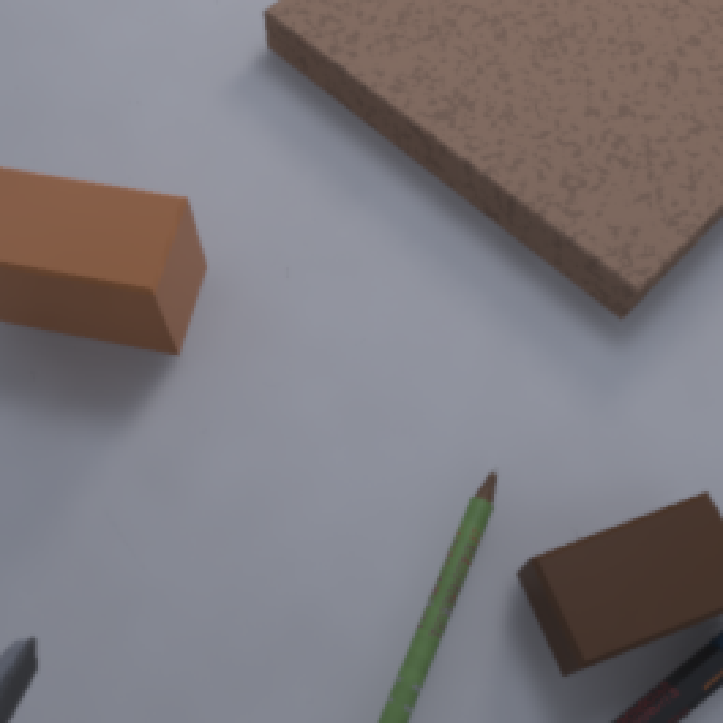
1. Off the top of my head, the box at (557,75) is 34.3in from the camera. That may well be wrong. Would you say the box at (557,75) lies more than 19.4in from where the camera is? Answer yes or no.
no
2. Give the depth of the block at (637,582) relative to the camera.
9.1in
